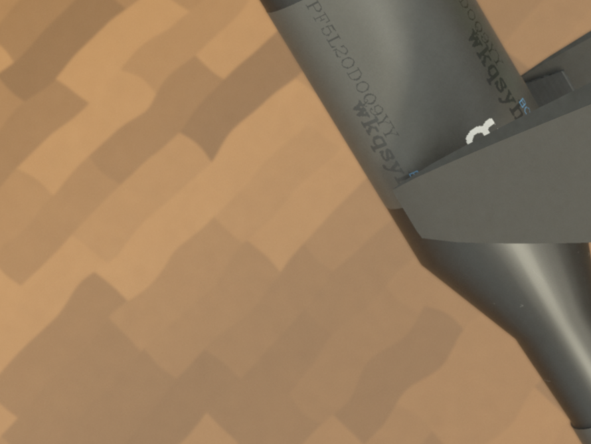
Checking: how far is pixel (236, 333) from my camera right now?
184.8cm.

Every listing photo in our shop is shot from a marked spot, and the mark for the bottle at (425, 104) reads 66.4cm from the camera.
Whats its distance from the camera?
That's given as 66.4cm.

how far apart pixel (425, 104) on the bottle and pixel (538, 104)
Straight line: 5.9cm.

